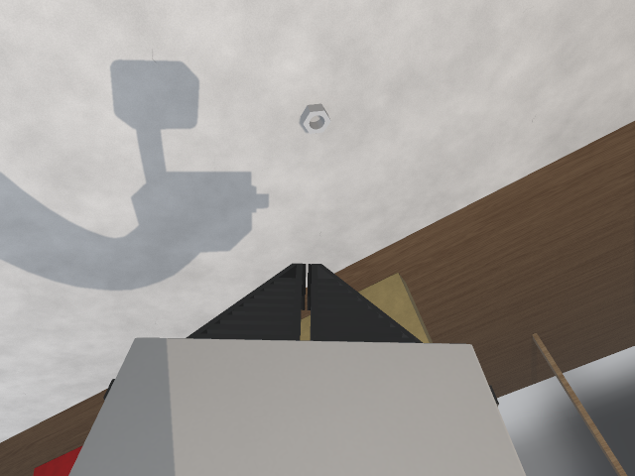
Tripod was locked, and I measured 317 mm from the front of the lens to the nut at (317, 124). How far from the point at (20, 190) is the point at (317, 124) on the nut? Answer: Approx. 234 mm.
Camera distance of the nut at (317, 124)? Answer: 317 mm.
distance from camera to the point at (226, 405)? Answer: Approx. 68 mm.
